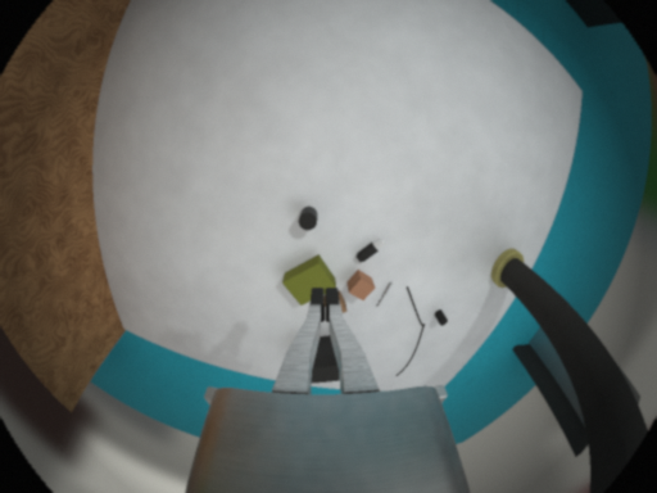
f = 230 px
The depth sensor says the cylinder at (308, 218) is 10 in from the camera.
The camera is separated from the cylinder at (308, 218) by 10 in.
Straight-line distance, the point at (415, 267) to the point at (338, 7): 14.5 in.
